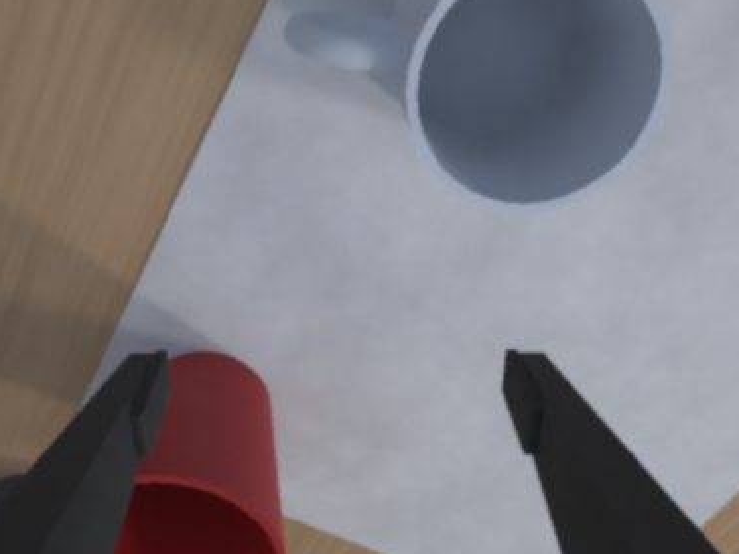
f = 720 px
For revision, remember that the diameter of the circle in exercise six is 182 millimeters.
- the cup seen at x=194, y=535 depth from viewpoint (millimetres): 314
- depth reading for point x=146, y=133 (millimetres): 287
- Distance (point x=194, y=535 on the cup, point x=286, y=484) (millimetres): 67
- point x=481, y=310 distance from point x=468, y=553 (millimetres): 155
